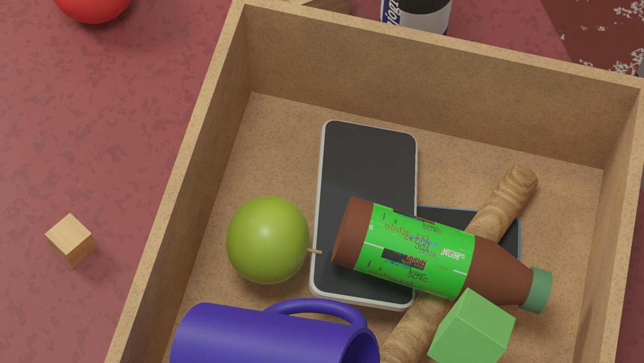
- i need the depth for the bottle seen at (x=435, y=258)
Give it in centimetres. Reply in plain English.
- About 78.5 cm.
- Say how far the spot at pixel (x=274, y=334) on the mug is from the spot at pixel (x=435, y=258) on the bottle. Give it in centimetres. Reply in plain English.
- 13.4 cm or so.
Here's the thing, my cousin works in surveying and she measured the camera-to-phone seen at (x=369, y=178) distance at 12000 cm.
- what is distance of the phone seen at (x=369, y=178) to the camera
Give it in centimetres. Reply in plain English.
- 12000 cm can't be right. It looks like about 88 cm.
